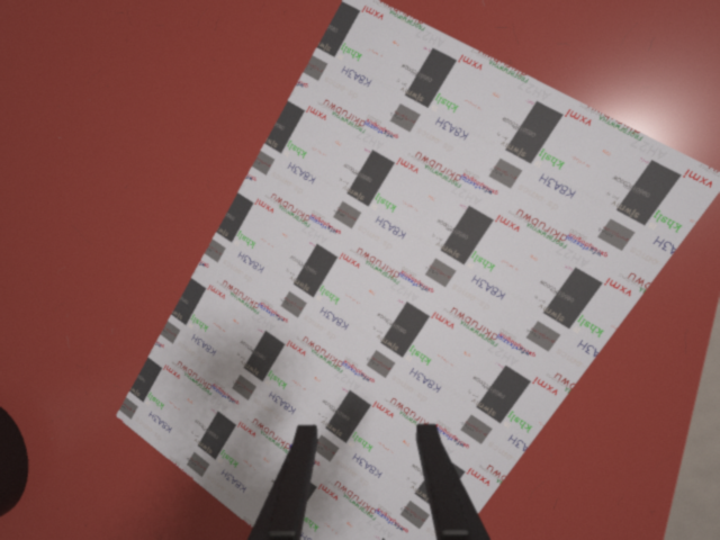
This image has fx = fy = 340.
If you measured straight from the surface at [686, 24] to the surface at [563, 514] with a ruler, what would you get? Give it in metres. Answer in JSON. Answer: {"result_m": 0.244}
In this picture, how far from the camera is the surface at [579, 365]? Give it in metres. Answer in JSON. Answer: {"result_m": 0.171}
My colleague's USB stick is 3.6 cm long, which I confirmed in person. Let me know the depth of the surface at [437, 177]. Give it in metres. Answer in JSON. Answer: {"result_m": 0.181}
